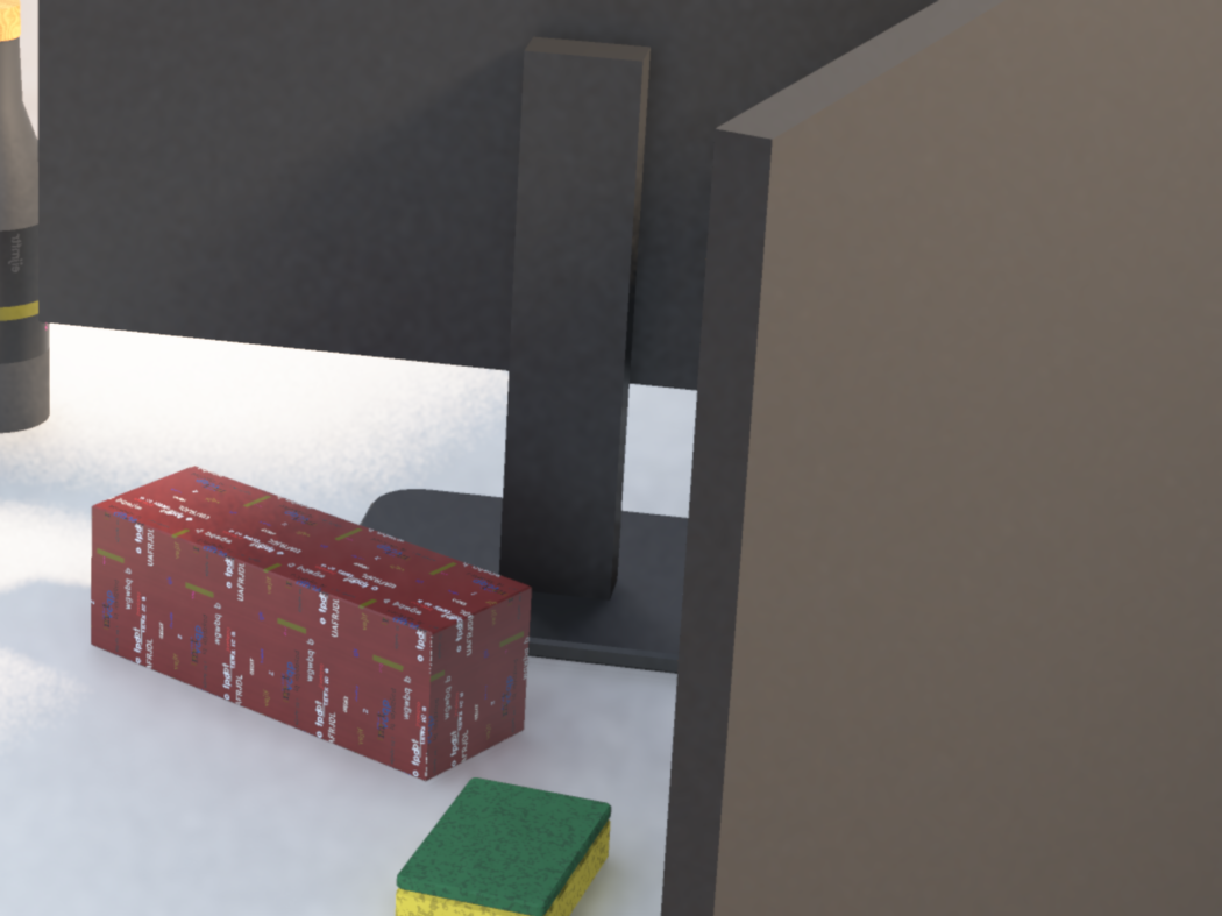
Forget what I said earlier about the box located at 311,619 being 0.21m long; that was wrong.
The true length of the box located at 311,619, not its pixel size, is 0.22m.
